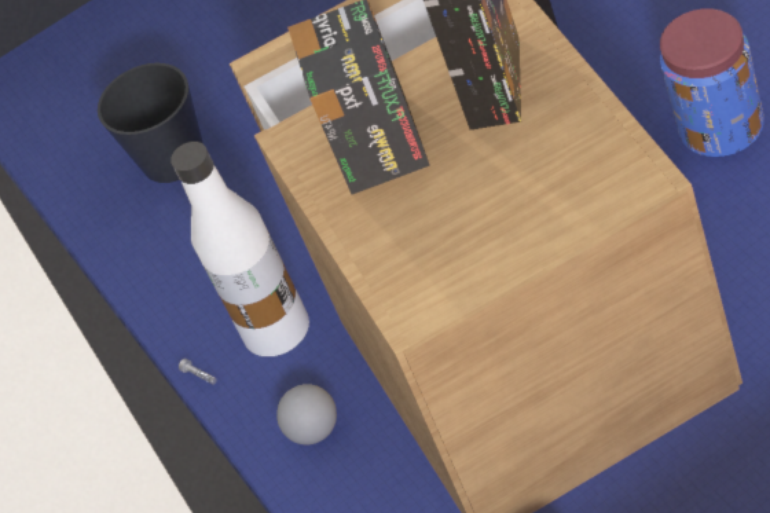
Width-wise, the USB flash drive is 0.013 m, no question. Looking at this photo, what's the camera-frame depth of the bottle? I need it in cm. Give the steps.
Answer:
Actual size ≈ 5.8 cm
Opposite edges: (203, 263), (267, 231)
Apparent size = √((267 - 203)² + (263 - 231)²) = 72 px
Focal length ≈ 2190 px
Distance = focal length · actual size / apparent size = 2190 · 5.8 / 72 = 176.4 cm
